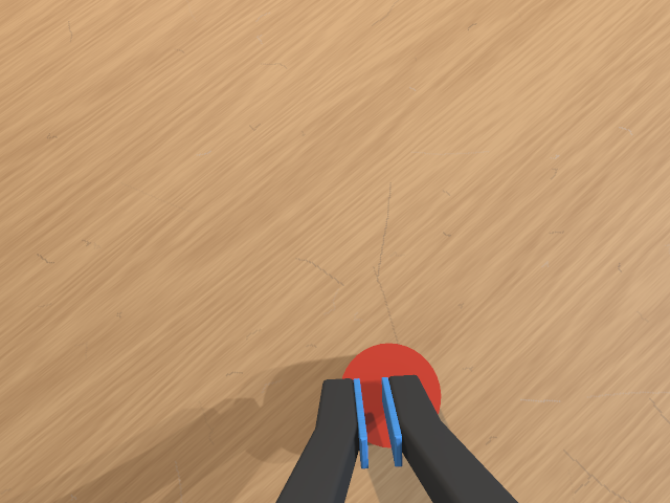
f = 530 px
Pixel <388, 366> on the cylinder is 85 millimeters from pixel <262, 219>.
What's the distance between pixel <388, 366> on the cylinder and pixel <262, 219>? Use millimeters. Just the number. 85
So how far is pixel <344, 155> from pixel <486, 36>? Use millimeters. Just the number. 88
